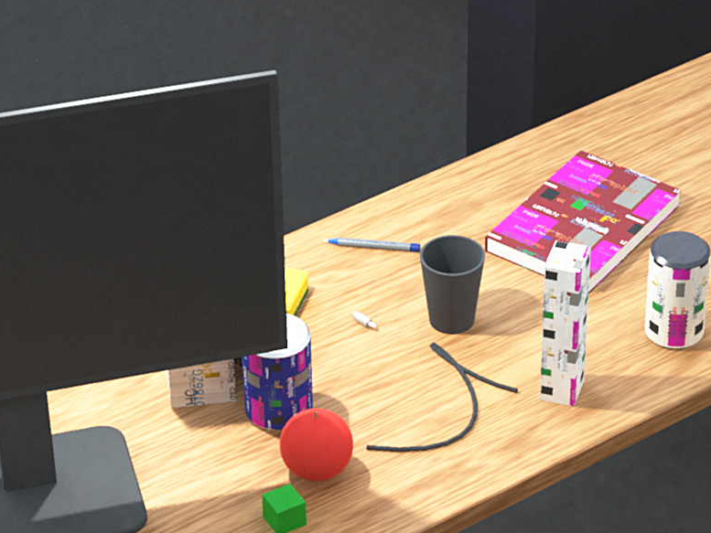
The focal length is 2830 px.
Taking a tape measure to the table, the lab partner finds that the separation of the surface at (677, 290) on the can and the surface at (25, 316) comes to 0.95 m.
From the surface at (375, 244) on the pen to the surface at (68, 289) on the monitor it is 0.74 m.
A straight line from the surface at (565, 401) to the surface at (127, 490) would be 0.63 m long.
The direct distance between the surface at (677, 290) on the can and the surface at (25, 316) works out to 0.95 m.
